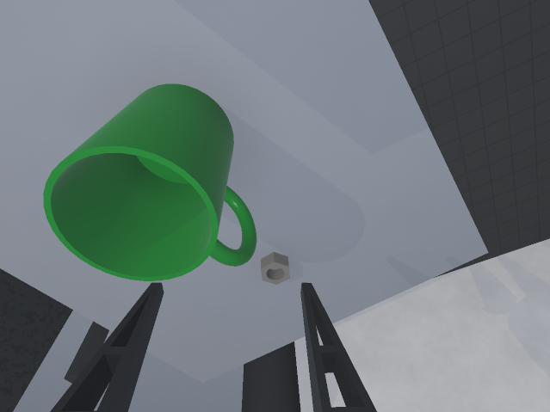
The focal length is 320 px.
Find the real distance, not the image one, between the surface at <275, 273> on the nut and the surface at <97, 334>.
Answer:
Approx. 1.546 m.
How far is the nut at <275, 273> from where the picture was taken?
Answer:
Approx. 0.302 m.
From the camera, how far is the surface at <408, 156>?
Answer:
Approx. 0.244 m.
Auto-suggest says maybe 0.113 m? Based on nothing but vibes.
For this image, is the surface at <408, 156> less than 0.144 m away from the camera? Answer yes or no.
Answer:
No.
